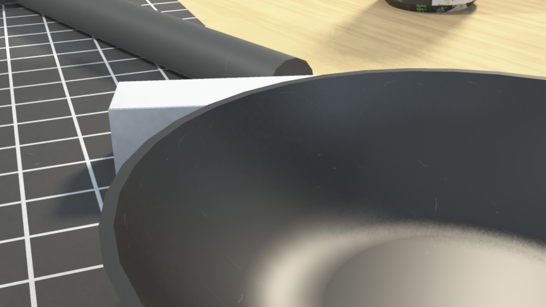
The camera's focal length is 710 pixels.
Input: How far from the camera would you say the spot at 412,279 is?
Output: roughly 18 centimetres
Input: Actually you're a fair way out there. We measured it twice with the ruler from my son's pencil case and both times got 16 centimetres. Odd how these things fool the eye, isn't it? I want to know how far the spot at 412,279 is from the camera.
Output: 16 centimetres
